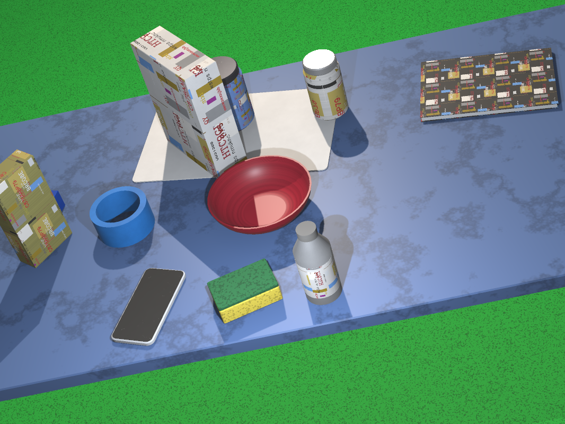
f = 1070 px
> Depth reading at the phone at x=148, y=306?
1.65 m
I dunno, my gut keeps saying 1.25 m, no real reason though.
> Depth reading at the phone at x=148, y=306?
1.65 m
